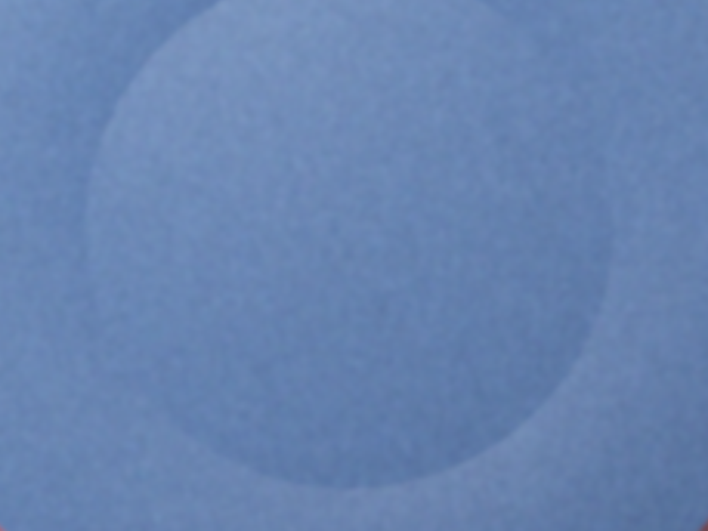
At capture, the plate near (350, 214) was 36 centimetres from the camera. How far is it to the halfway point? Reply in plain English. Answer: It works out to 18 centimetres.
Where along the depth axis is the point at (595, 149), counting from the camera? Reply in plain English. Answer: Depth: 35.8 centimetres.
